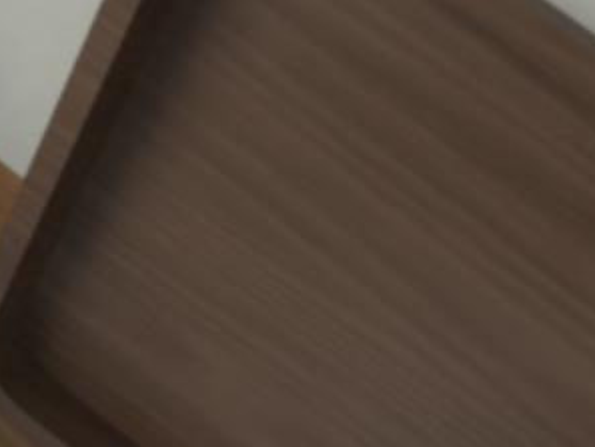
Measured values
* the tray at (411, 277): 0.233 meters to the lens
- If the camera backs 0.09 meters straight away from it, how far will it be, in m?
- 0.323 meters
